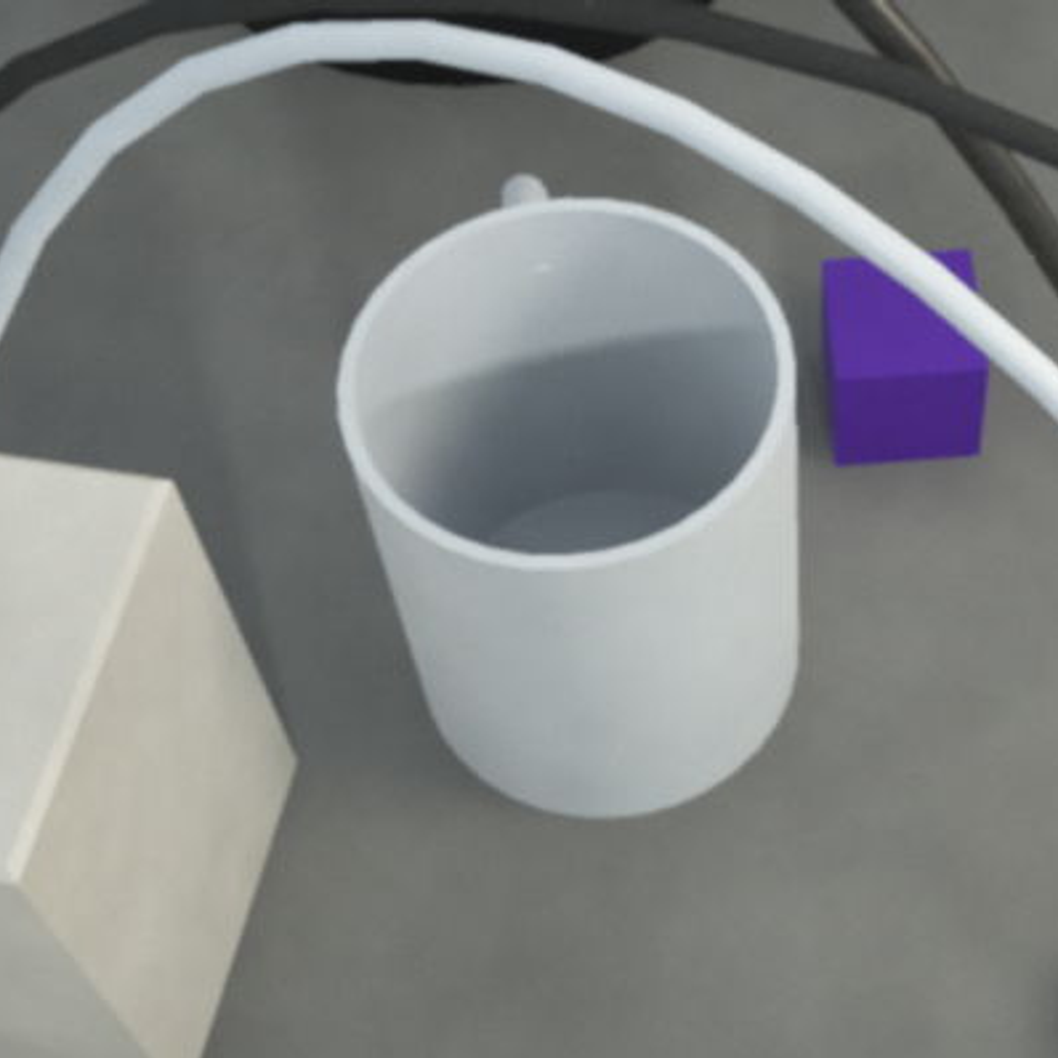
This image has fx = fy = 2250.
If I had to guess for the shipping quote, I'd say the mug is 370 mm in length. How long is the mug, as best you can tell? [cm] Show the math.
Depth ~ 49.0 cm
Opposite edges: (561, 199), (575, 813)
Size in the image = sqrt((575 - 561)**2 + (813 - 199)**2) = 614 px
True size = depth * size in the image / focal length = 49.0 * 614 / 2250 = 13.4 cm
